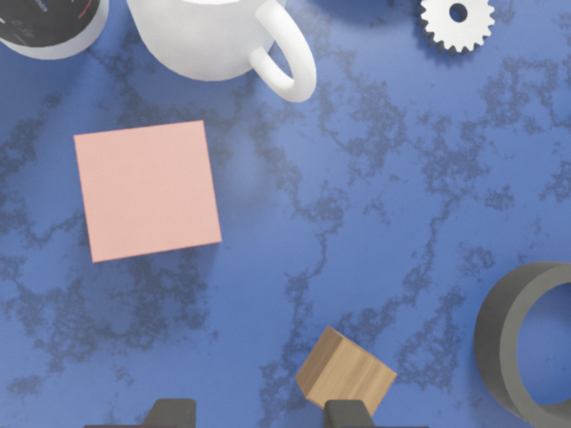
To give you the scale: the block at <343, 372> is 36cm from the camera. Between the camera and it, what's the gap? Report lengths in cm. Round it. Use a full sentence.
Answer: The distance between the lens and the block at <343, 372> is 36cm.
